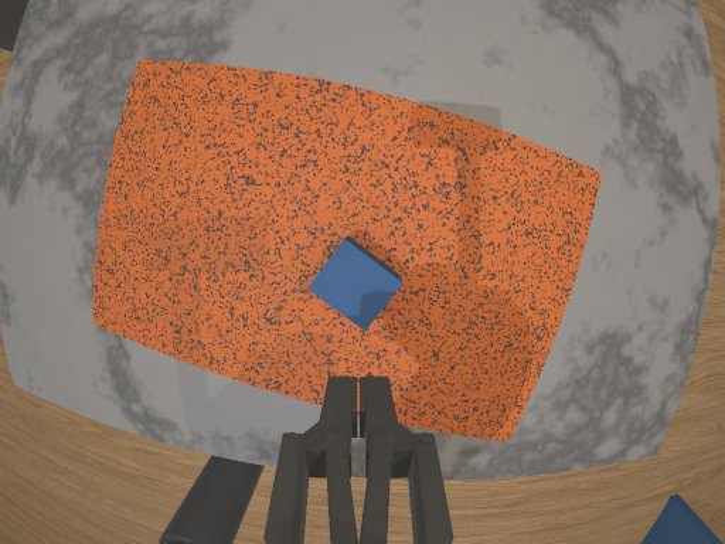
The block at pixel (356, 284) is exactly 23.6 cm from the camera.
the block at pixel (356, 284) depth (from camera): 23.6 cm.
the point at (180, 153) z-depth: 25.8 cm.
